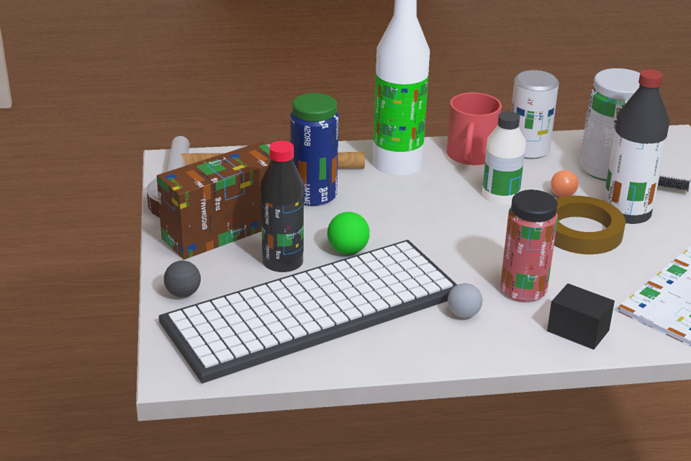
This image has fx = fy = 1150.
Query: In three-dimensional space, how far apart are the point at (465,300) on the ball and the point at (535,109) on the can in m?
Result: 0.44 m
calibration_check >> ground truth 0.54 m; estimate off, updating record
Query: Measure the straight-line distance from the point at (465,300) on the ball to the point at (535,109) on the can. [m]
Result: 0.54 m
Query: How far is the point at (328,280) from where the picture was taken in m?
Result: 1.79 m
